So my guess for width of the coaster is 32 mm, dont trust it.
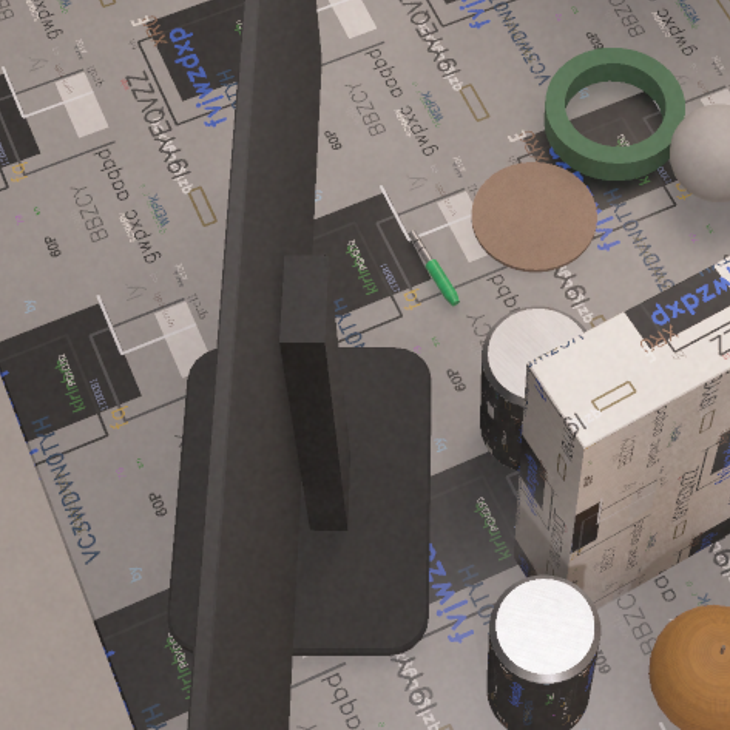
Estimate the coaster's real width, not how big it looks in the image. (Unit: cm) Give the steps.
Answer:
Depth: about 144.5 cm
Edges: (471, 217), (596, 217)
Span in the image = 596 - 471 = 125 px
Focal length: about 1960 px
Real span = depth * span in the image / focal length = 144.5 * 125 / 1960 = 9.2 cm
